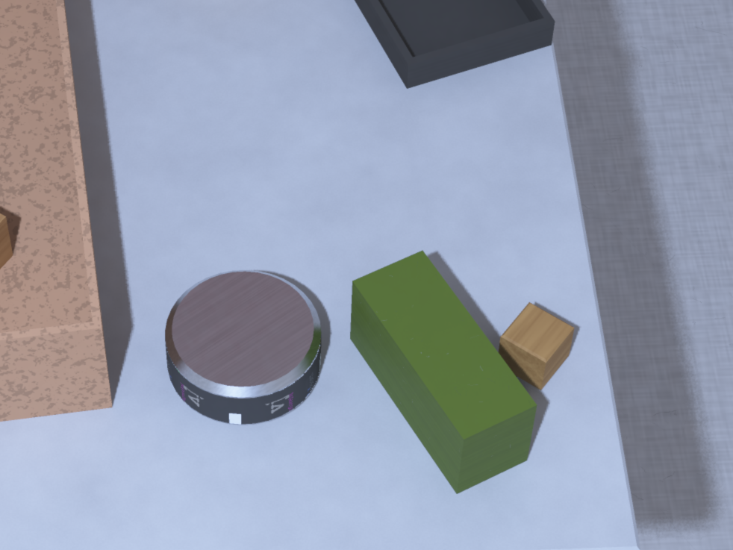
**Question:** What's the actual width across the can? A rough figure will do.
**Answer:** 0.08 meters

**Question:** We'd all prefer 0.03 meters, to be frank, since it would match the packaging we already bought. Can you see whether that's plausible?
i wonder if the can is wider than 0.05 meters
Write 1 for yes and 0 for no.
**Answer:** 1

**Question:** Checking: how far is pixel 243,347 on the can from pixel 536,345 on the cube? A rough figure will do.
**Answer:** 0.16 meters

